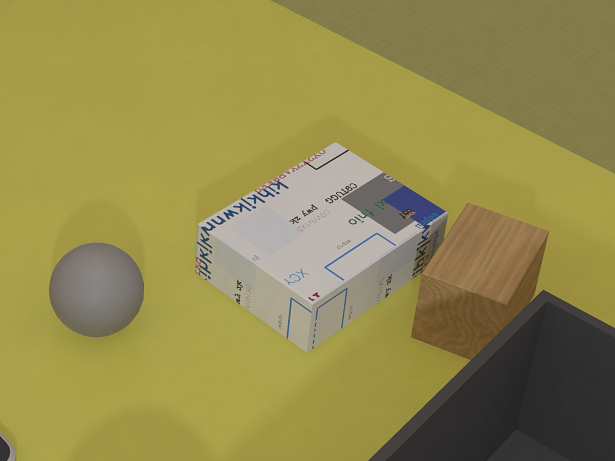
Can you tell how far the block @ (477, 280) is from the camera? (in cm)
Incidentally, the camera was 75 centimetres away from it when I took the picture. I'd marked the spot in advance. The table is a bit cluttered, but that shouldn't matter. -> 75 centimetres.
